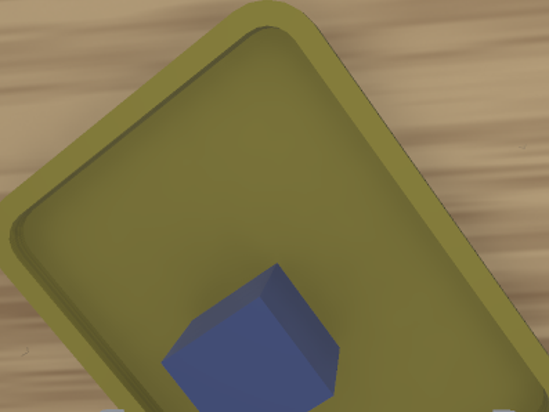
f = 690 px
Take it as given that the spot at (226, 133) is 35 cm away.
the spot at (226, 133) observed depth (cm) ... 35
